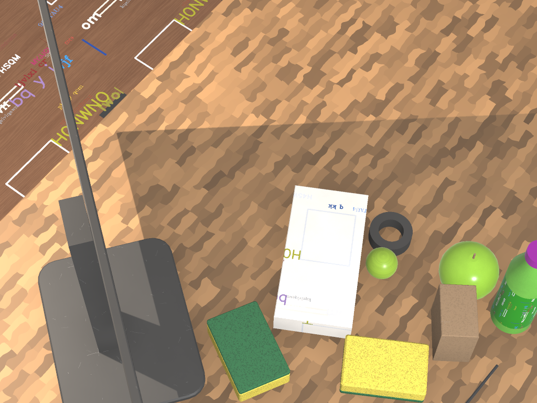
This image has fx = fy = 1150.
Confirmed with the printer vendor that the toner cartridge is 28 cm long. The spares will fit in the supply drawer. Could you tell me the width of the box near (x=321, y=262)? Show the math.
Distance ≈ 141.5 cm
Edges: (284, 256), (359, 267)
Span in the image = √((359 - 284)² + (267 - 256)²) = 76 px
Real span = distance · span in the image / focal length = 141.5 · 76 / 1150 = 9.4 cm
